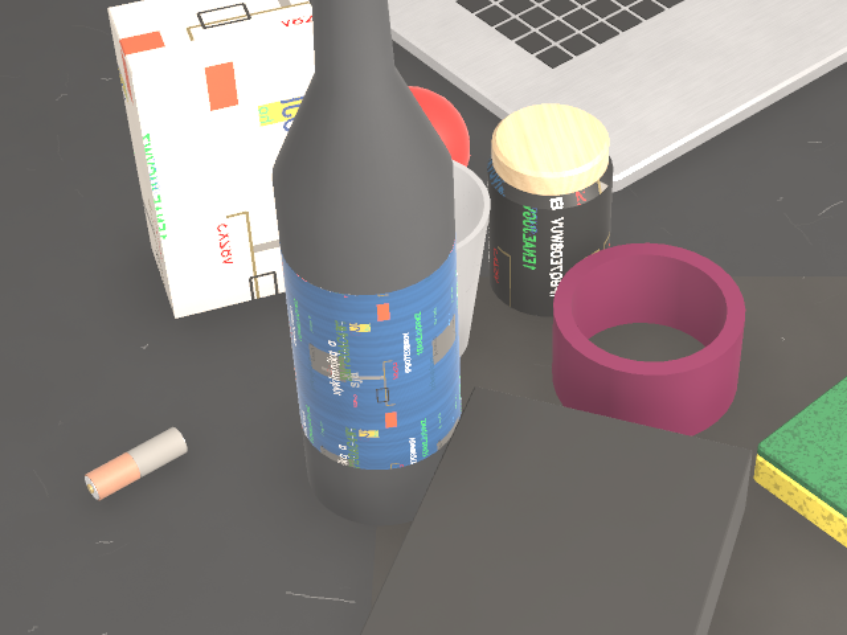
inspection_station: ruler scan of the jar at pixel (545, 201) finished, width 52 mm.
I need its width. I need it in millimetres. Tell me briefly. 52mm wide.
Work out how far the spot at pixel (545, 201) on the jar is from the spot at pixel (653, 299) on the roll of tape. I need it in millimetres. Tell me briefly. It comes to 74mm.
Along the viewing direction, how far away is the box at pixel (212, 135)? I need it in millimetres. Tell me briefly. 788mm.
